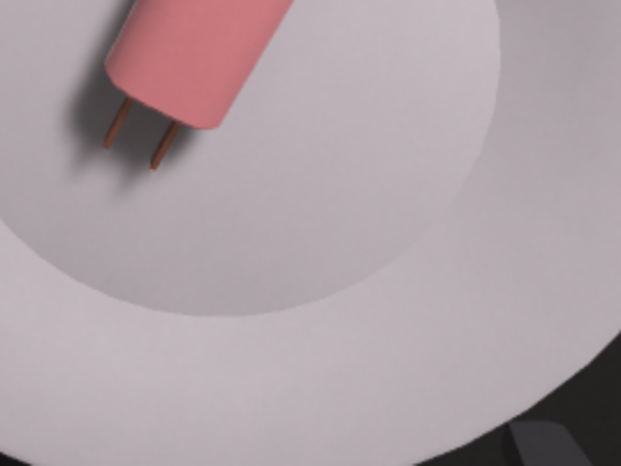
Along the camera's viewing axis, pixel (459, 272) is 11.7 in out.
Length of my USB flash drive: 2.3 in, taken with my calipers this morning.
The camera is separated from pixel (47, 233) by 11.4 in.
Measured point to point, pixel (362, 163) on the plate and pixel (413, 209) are 0.8 in apart.
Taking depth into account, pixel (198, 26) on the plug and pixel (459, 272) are 4.1 in apart.
